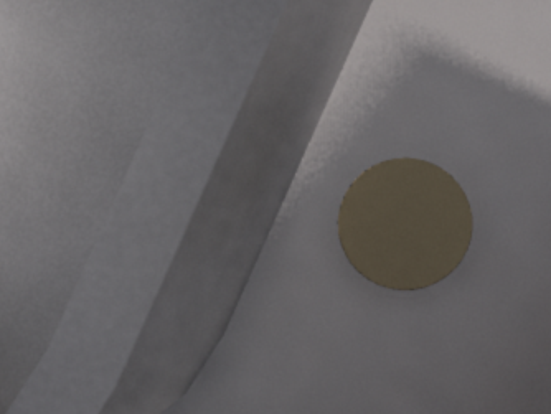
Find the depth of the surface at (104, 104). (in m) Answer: Looks like 0.149 m.
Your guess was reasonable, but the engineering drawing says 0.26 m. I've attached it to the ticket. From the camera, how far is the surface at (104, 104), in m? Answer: Using the given value, 0.26 m.
